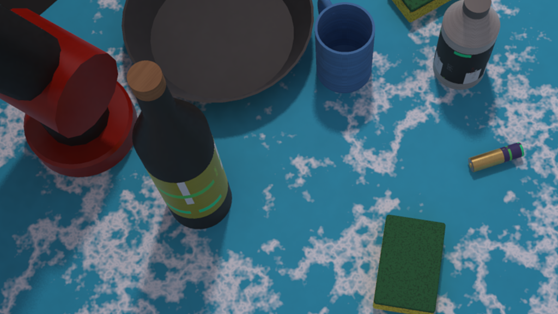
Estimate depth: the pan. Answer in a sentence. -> Seen from the camera, the pan lies at a depth of 1036mm.
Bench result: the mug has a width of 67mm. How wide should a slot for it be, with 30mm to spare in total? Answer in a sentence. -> It works out to 97mm.
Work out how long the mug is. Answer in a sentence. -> The overall length of the mug works out to 111mm.
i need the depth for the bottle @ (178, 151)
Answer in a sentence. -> The bottle @ (178, 151) has a depth from the camera of 752mm.
